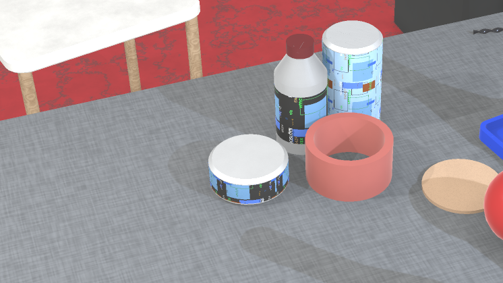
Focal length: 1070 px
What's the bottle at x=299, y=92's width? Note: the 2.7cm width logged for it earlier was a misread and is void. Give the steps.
Distance ≈ 115.2 cm
Opposite edges: (274, 94), (327, 94)
Size in the image = 327 − 274 = 53 px
Actual size = distance × size in the image ÷ focal length = 115.2 × 53 ÷ 1070 = 5.7 cm
